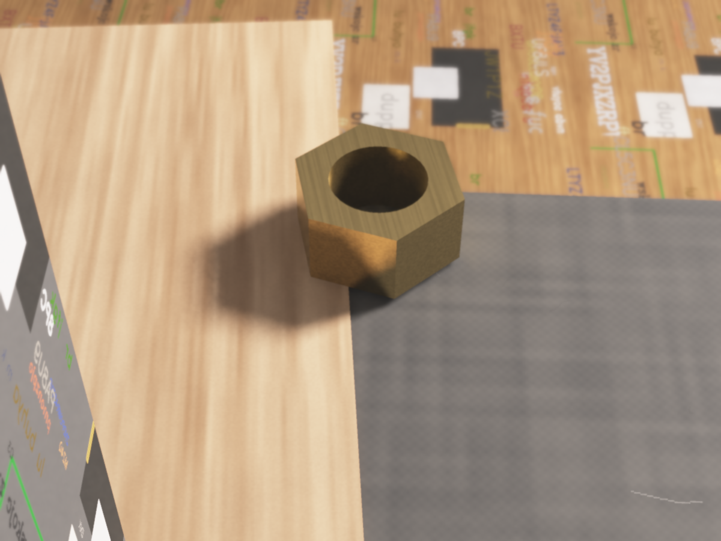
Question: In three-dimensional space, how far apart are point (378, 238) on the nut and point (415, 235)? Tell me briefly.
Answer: About 9 mm.

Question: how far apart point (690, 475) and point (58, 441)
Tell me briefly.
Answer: Estimated: 144 mm.

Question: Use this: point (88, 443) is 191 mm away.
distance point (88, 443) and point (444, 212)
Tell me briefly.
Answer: 118 mm

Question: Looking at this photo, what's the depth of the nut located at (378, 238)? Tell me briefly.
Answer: The depth is 274 mm.

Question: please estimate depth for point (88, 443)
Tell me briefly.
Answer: That's given as 191 mm.

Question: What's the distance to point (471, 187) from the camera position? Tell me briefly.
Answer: 1230 mm.

